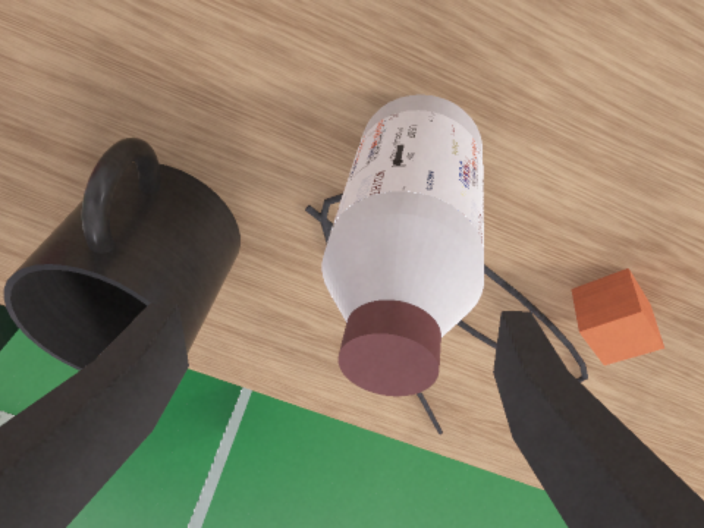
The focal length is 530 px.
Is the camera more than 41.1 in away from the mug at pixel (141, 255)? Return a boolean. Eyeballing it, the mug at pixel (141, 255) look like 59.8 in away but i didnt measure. false
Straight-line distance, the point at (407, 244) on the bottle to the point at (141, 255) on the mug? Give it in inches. 5.1 in
